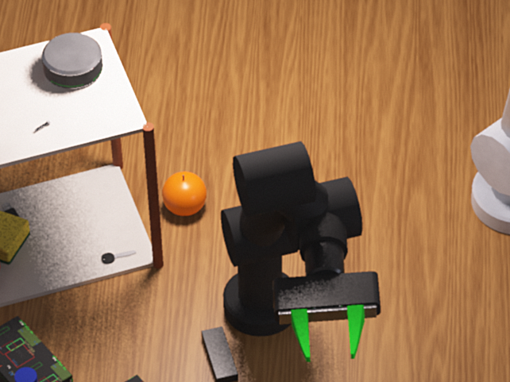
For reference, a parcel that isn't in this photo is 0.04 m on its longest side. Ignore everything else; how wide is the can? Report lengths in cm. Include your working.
Depth ~ 314.0 cm
Edges: (42, 60), (102, 60)
Size in the image = 102 - 42 = 60 px
Focal length ~ 2230 px
Physical size = depth * size in the image / focal length = 314.0 * 60 / 2230 = 8.4 cm
